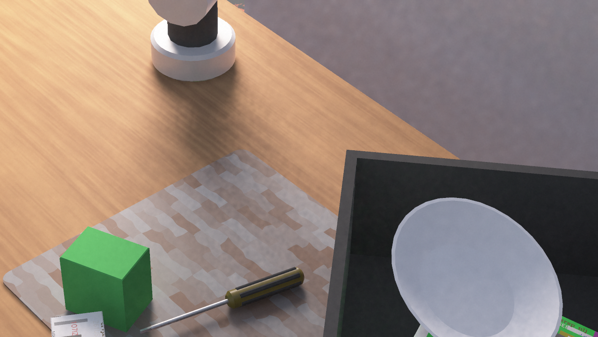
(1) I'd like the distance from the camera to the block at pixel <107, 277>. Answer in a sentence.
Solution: That's 43.9 inches.
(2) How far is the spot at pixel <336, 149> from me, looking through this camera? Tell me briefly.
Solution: 53.5 inches from the camera.
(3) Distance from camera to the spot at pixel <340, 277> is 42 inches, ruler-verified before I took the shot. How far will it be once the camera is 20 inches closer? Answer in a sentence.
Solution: That comes to 22 inches.
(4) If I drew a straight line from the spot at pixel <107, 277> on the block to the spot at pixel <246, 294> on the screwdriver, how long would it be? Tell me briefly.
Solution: 5.3 inches
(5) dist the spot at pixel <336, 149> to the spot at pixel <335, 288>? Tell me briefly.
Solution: Straight line: 14.1 inches.
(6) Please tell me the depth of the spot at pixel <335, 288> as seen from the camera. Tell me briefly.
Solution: 41.6 inches from the camera.
